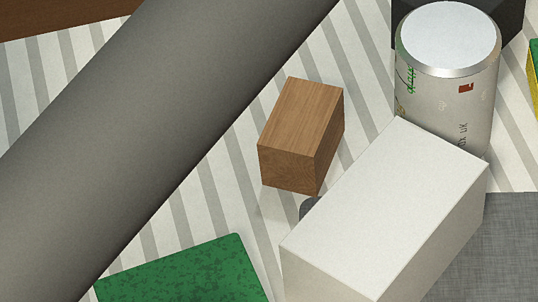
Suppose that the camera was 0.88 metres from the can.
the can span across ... 0.082 metres
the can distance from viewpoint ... 0.88 metres
